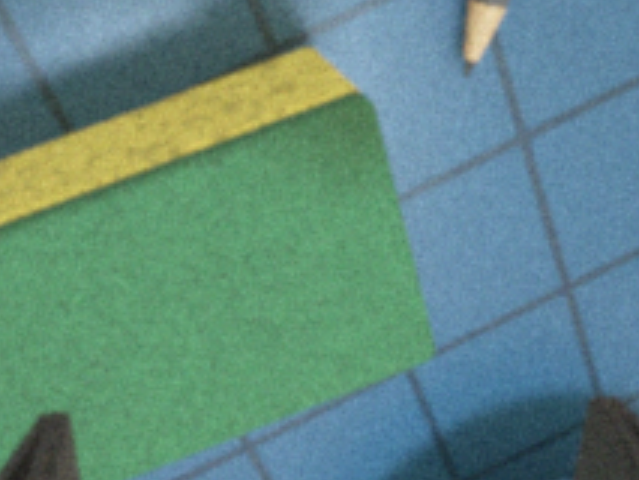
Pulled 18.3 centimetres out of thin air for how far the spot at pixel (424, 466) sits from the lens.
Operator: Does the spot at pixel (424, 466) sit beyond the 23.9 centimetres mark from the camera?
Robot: yes
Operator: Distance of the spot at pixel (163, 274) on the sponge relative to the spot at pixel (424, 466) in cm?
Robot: 12.8 centimetres
